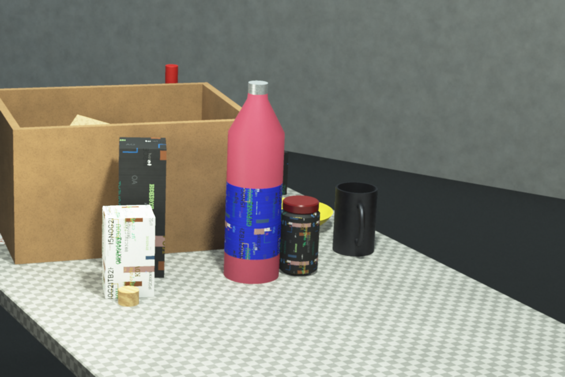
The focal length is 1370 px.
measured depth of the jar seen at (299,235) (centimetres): 215
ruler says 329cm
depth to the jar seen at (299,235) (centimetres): 329
